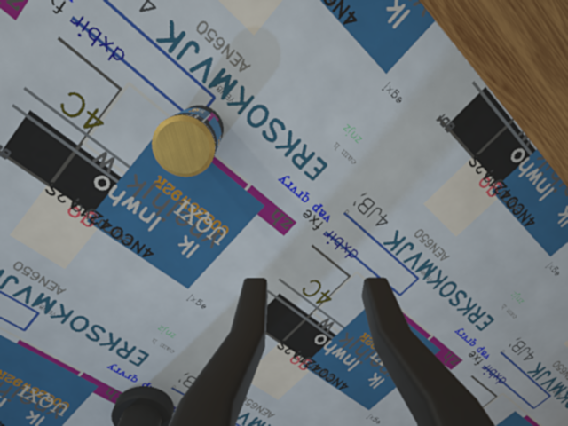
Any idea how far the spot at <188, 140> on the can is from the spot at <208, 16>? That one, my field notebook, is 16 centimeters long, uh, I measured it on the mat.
About 17.5 centimeters
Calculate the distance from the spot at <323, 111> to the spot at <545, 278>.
About 43.7 centimeters
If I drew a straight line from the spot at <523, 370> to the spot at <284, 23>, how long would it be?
About 67 centimeters
